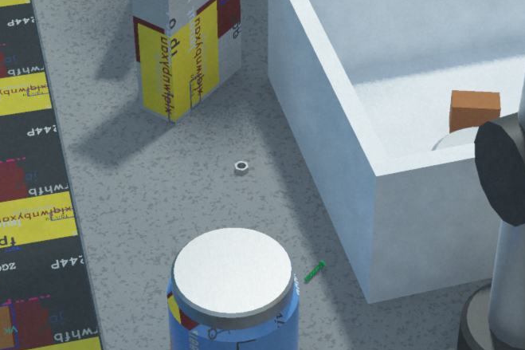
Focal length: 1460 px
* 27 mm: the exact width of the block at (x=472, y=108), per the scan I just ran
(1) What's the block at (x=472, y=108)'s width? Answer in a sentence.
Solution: The stated value is 27 mm.
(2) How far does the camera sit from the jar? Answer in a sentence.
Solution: The camera is 859 mm from the jar.
